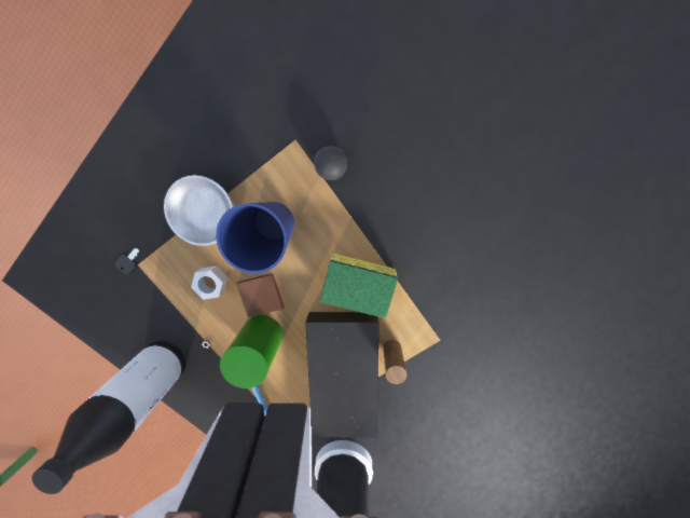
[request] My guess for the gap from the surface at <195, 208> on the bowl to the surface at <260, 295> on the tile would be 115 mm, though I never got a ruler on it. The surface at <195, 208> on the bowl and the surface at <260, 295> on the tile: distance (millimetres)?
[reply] 141
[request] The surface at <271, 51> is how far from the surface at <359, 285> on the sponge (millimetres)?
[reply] 296
